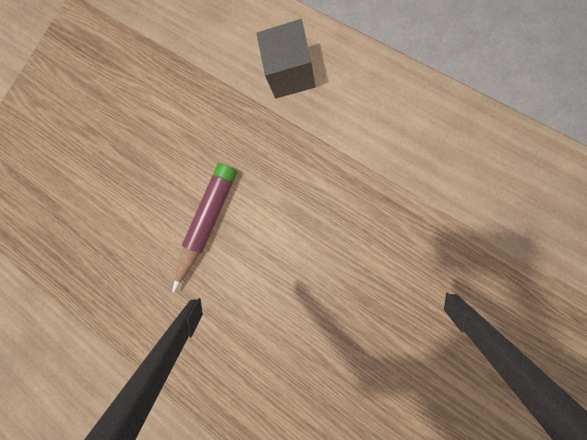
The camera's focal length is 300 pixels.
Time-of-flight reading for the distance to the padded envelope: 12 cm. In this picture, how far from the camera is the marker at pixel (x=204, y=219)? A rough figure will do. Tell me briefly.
Along the camera's viewing axis, the marker at pixel (x=204, y=219) is 23 cm out.
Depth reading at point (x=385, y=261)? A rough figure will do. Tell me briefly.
Measured from the camera, point (x=385, y=261) is 22 cm away.
